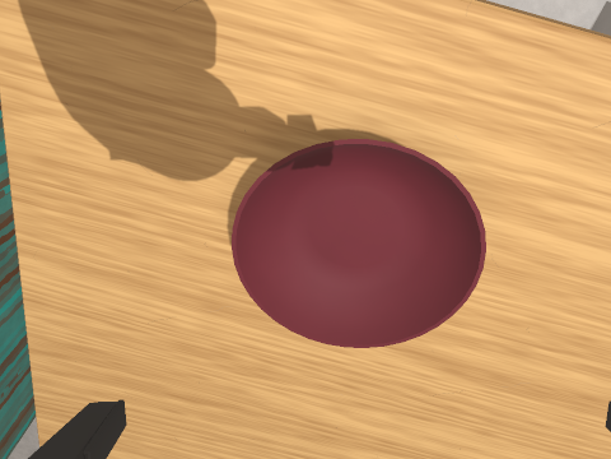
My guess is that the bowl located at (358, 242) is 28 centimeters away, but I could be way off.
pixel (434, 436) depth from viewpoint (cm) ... 45.9
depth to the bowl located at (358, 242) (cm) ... 34.7
